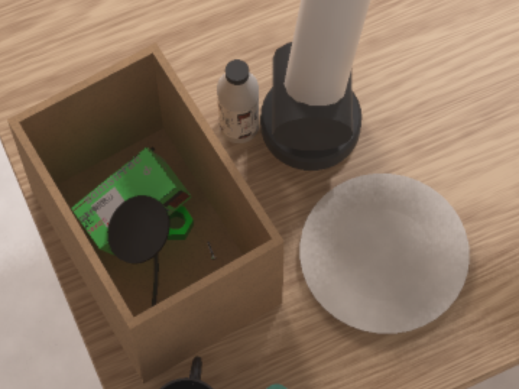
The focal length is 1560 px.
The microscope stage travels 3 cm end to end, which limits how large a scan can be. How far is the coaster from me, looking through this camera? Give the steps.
Actual size ≈ 8.4 cm
Opposite edges: (114, 253), (162, 205)
Apparent size = √((162 - 114)² + (253 - 205)²) = 68 px
Distance = focal length · actual size / apparent size = 1560 · 8.4 / 68 = 192.7 cm
